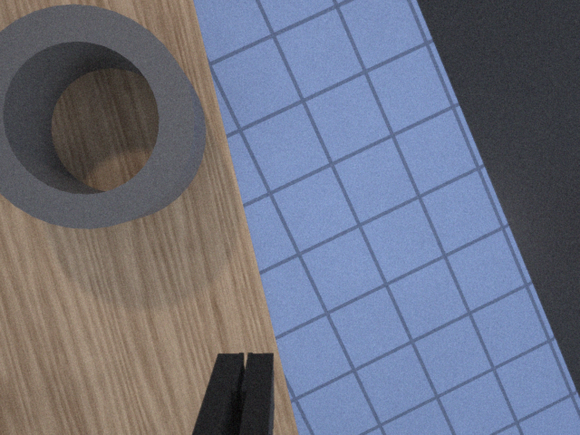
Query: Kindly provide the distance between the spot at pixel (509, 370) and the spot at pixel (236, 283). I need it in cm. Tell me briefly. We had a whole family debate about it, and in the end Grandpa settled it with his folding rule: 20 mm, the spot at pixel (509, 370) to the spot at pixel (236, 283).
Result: It looks closer to 20.2 cm, so I'd double-check that 20 mm.
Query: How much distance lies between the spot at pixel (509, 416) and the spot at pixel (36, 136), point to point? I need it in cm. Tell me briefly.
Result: Approximately 36 cm.
